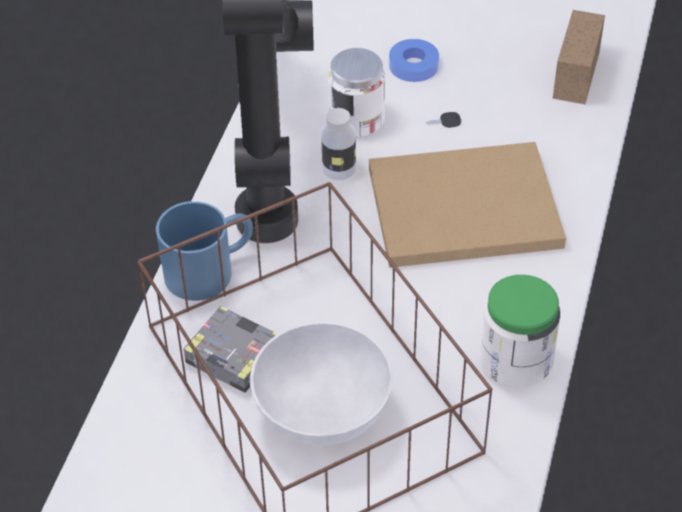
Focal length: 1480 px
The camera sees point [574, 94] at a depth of 2.01 meters.
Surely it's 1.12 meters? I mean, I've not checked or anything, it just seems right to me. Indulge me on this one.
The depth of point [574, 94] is 2.01 meters.
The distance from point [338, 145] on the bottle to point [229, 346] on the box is 0.32 meters.
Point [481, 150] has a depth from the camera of 1.93 meters.
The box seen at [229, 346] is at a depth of 1.71 meters.
